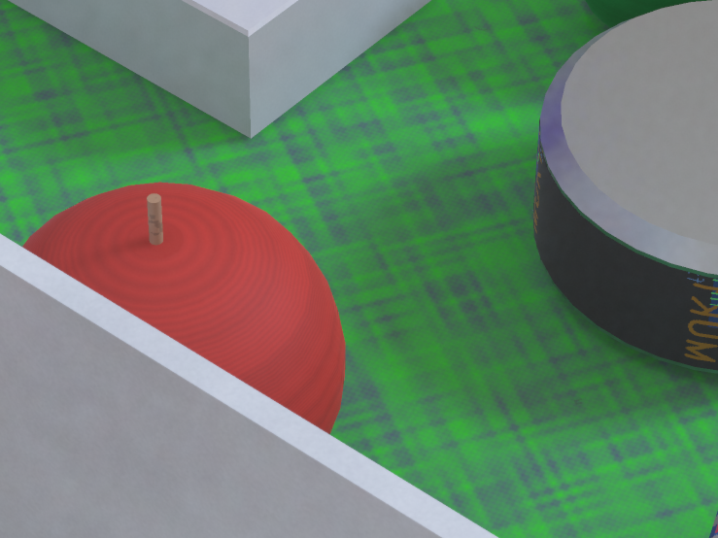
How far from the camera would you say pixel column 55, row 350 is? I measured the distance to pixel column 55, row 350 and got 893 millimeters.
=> 893 millimeters
